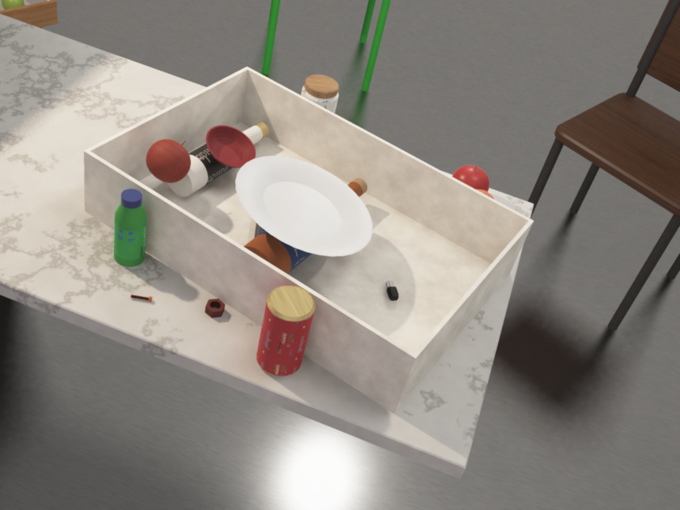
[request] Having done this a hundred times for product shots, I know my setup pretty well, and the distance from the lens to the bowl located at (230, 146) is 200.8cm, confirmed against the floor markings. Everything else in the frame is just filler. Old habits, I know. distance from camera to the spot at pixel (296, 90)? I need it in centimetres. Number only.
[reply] 423.8
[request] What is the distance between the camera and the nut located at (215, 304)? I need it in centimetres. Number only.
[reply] 172.3
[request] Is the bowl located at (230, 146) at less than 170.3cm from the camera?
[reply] No
